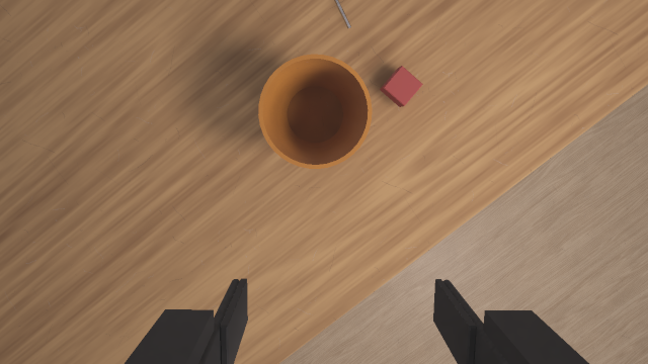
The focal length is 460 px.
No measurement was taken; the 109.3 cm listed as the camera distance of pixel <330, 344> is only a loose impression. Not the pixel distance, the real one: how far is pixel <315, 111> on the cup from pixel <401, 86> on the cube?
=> My estimate is 7.8 cm.
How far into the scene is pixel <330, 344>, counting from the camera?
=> About 119.1 cm.
